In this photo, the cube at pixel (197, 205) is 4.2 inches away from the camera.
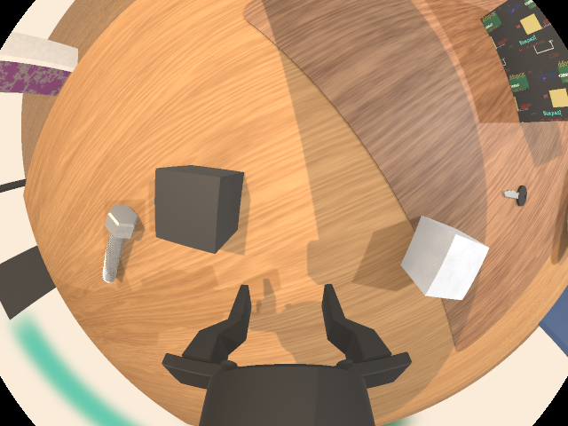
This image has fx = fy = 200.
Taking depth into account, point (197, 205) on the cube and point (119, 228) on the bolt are 4.1 inches apart.
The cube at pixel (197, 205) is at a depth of 4.2 inches.
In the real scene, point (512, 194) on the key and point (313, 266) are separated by 9.1 inches, point to point.
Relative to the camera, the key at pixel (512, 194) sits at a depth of 4.6 inches.
